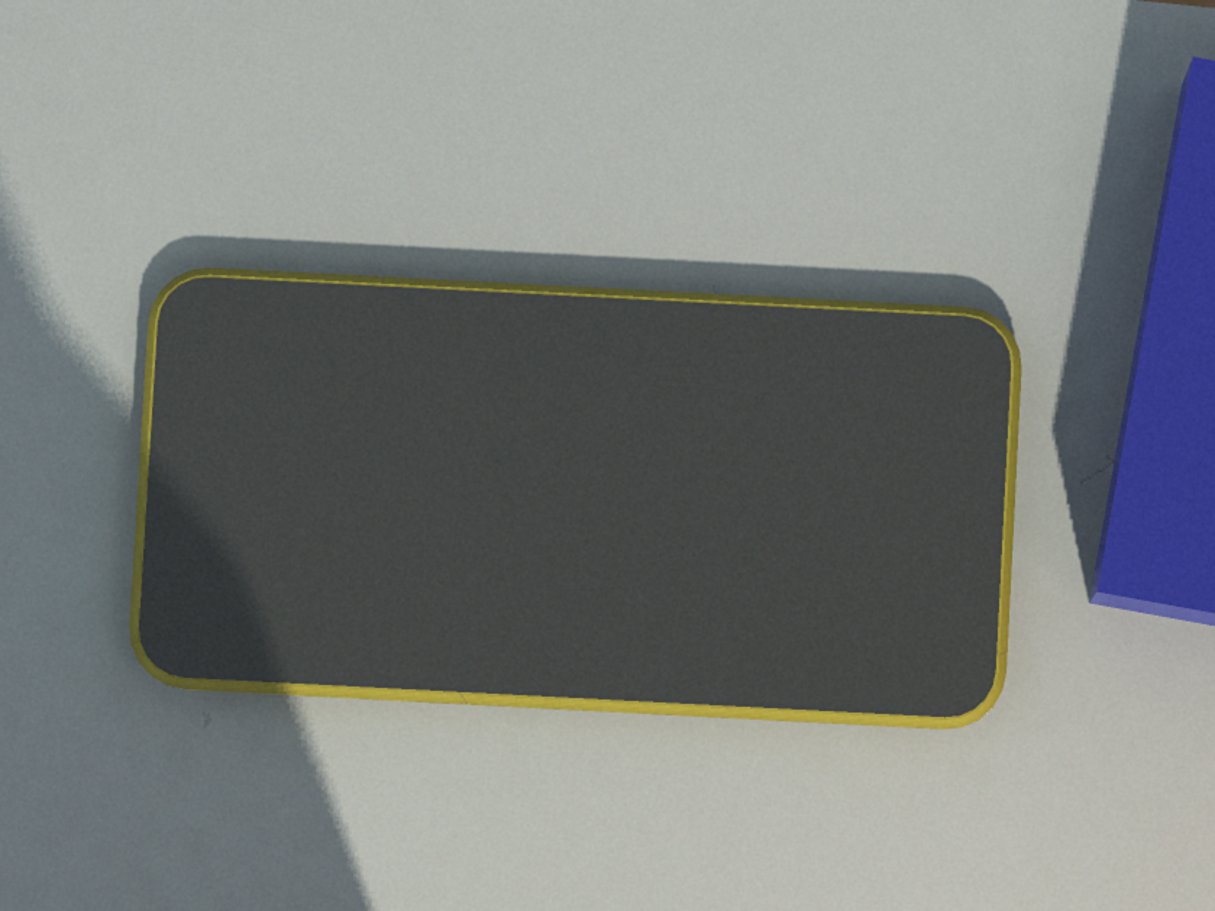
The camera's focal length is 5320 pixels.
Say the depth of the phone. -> 0.975 meters
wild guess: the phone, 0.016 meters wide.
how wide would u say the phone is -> 0.078 meters
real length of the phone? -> 0.16 meters
